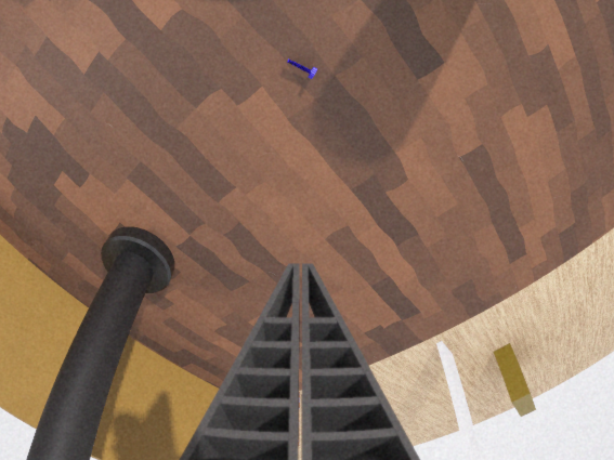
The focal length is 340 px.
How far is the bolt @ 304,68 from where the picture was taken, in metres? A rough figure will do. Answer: 0.24 m.
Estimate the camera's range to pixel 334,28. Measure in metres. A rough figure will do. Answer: 0.23 m.
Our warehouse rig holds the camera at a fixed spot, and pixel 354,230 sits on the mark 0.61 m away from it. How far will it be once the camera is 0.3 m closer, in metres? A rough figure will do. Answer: 0.31 m.
